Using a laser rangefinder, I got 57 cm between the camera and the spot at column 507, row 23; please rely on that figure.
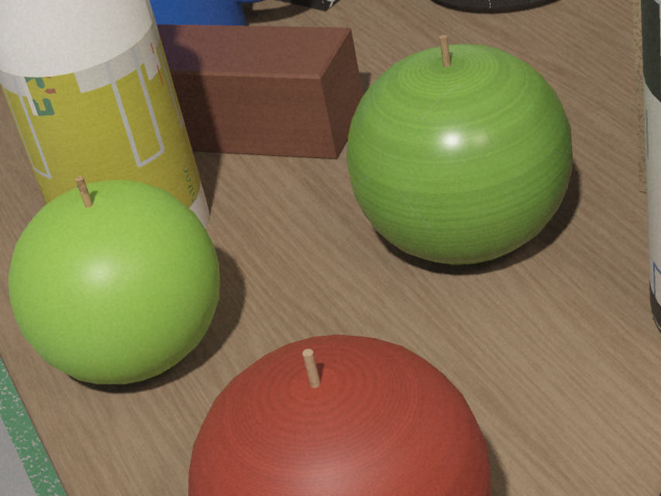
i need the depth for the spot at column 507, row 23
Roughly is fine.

57 cm

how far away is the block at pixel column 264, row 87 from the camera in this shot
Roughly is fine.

50 cm

